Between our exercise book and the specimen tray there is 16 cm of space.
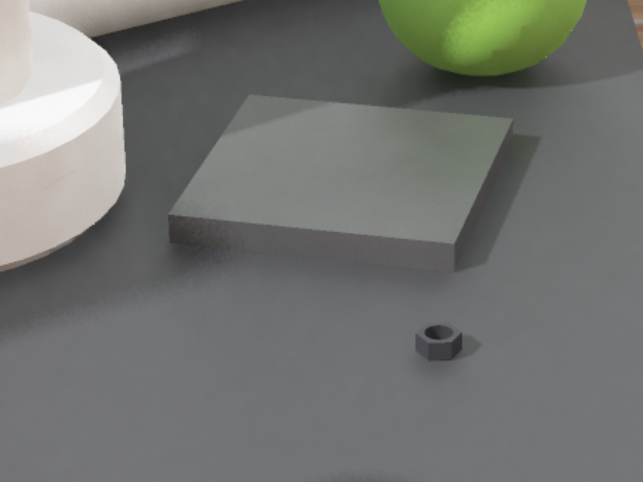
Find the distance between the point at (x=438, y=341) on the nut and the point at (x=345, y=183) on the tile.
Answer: About 8 cm, straight-line.
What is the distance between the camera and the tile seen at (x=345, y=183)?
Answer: About 73 cm from the camera.
